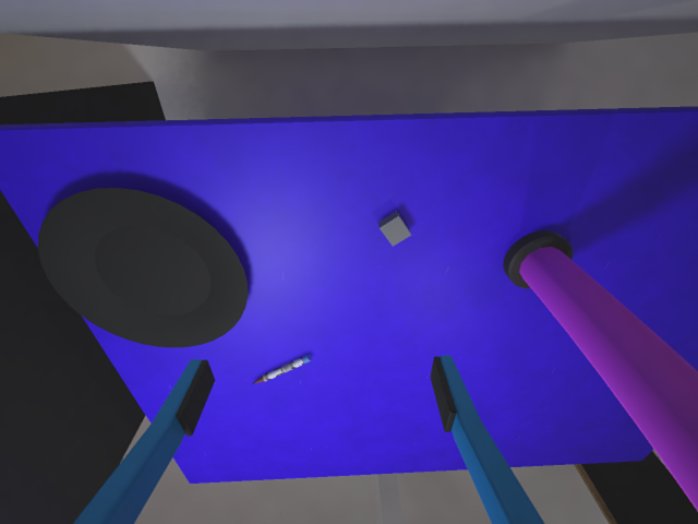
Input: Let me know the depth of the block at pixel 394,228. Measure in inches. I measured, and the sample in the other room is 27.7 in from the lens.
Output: 16.1
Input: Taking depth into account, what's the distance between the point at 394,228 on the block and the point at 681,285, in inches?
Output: 19.3
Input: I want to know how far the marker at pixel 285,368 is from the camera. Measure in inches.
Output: 21.9
